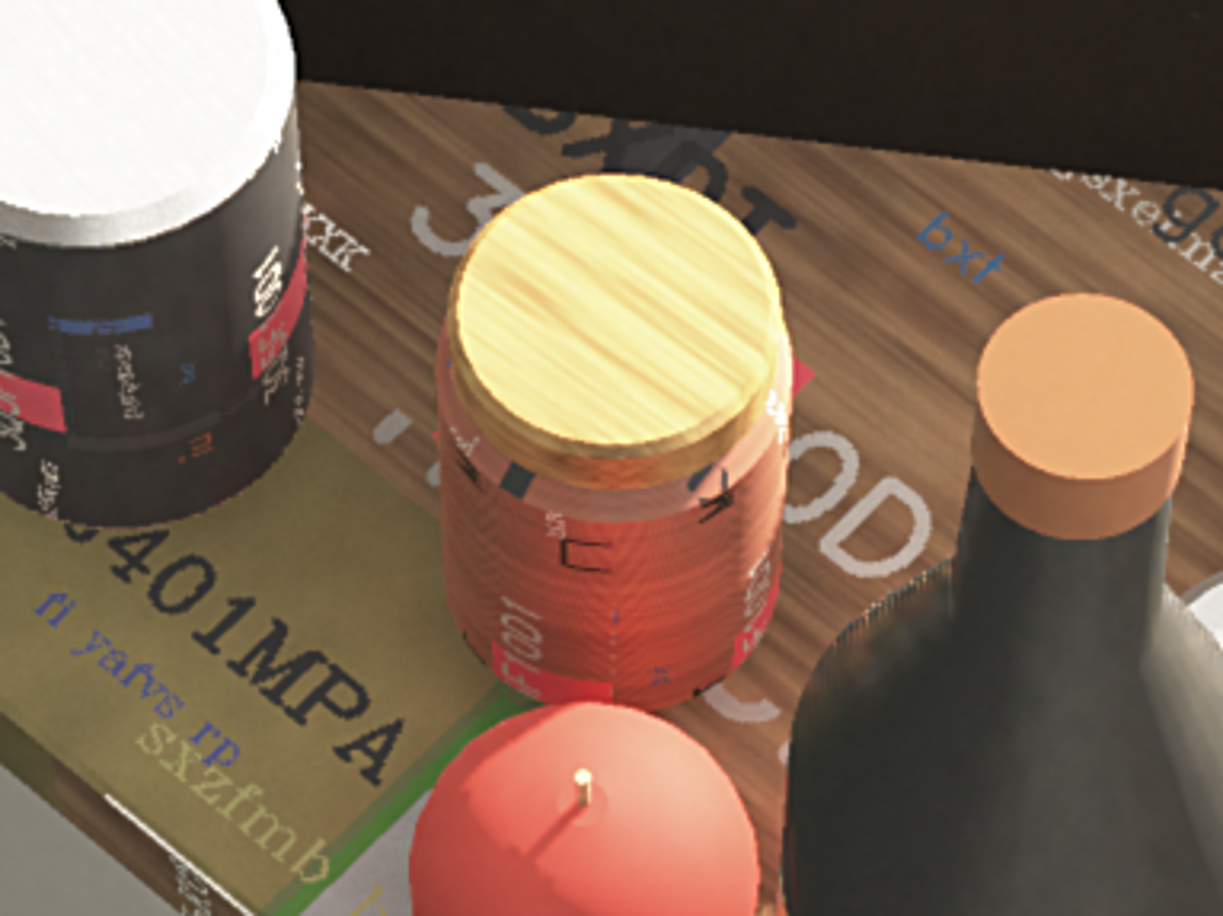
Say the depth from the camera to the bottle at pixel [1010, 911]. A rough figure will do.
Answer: Around 0.91 meters.
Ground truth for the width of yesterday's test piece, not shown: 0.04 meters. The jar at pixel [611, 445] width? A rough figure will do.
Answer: About 0.06 meters.
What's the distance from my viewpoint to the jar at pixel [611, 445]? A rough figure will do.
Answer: Around 1.06 meters.
